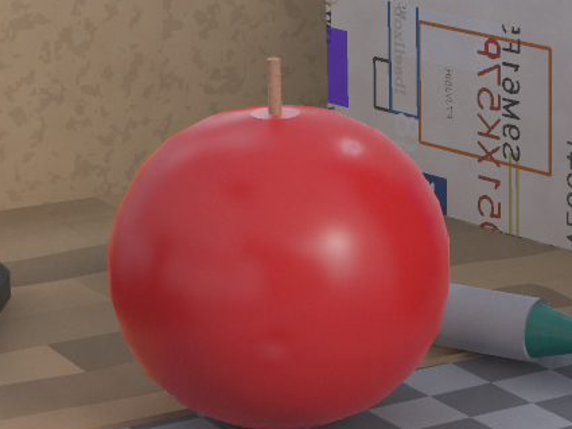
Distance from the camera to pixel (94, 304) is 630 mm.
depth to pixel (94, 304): 630 mm.
